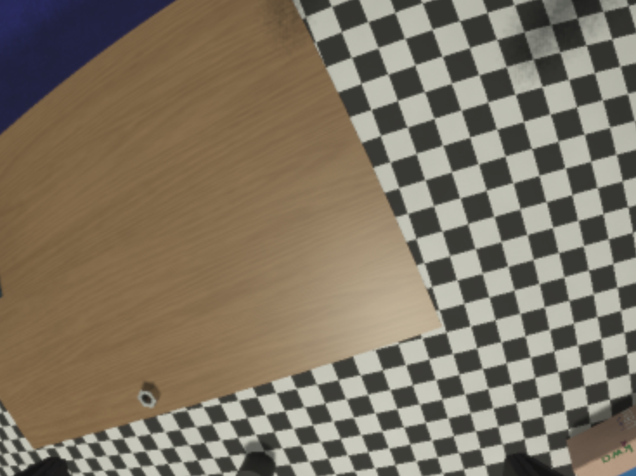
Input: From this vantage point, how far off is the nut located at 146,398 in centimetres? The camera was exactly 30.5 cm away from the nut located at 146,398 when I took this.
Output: 30.5 cm.
